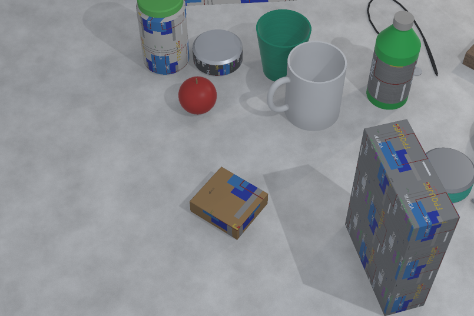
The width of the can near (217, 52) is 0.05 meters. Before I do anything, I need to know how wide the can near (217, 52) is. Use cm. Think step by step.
Real size ~ 5.0 cm (as stated)
Answer: 5.0 cm
